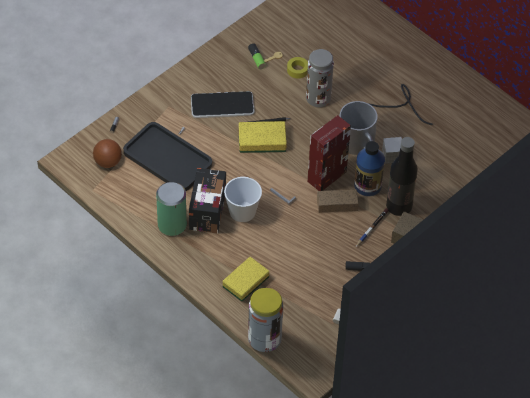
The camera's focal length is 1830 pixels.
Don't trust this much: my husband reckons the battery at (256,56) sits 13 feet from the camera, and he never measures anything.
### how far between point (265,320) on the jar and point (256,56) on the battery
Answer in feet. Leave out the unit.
3

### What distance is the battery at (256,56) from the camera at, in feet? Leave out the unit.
15

